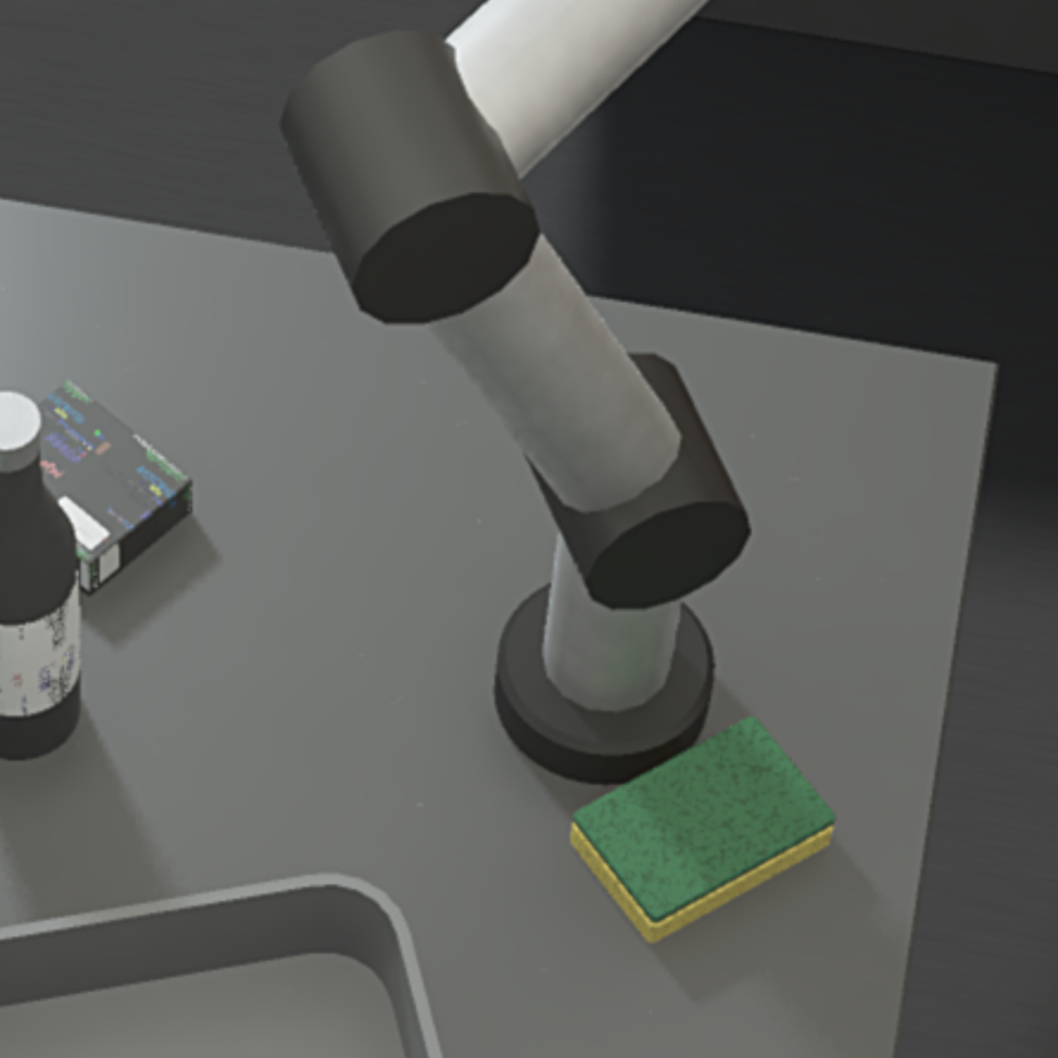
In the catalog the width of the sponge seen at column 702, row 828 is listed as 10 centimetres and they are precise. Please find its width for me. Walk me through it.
True size = 10.0 cm (your figure)
There's nothing to calculate: the width is 10.0 cm.
